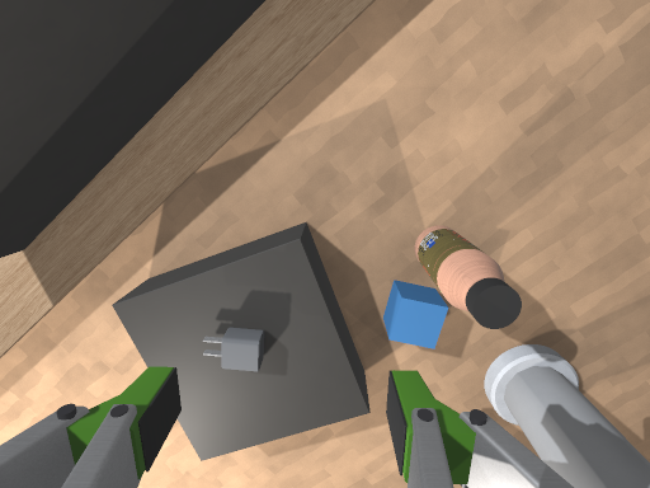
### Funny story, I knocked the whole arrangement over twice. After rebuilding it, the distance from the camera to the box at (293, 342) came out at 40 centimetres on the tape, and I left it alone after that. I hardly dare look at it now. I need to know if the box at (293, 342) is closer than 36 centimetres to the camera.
no

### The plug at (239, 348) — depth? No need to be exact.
37 centimetres

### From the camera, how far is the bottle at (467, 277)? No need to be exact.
31 centimetres

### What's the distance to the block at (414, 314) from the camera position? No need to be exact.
41 centimetres

